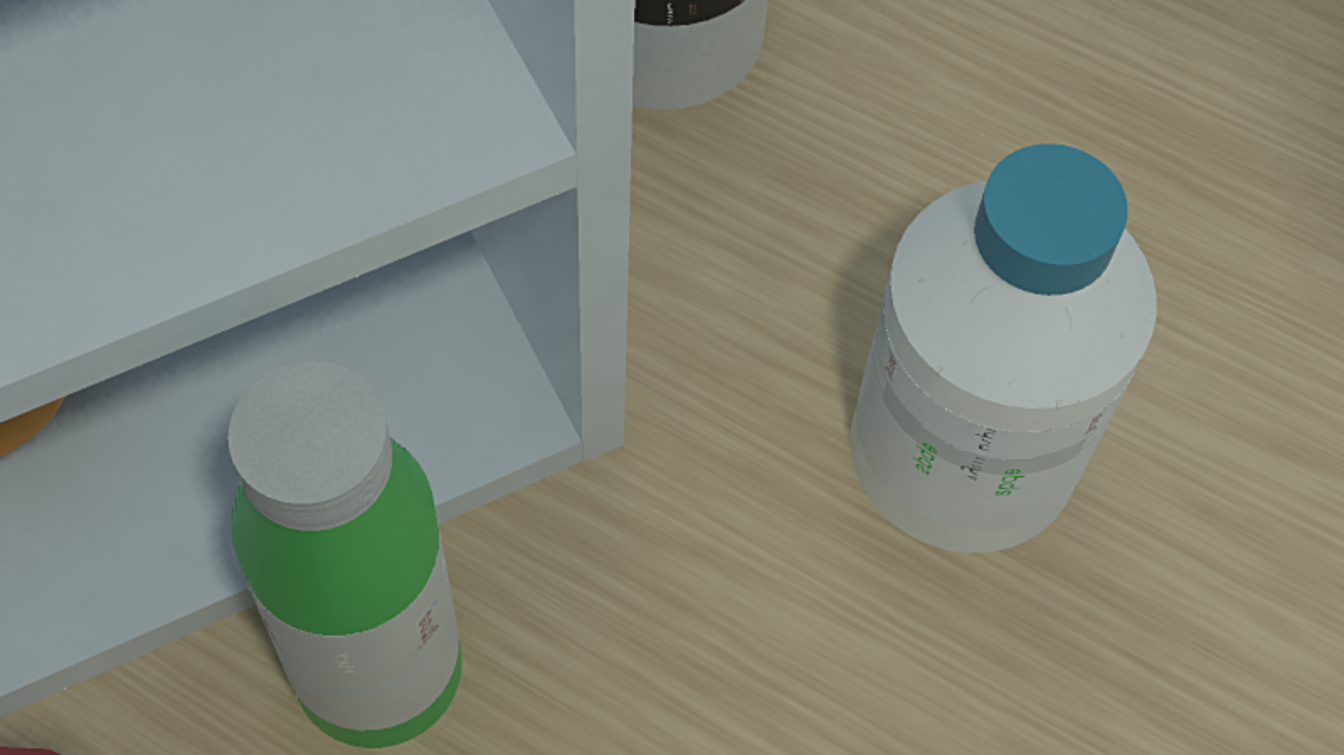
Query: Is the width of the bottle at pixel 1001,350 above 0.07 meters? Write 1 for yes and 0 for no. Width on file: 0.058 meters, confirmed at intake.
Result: 0
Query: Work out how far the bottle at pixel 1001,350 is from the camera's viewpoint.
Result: The bottle at pixel 1001,350 is at a depth of 0.435 meters.
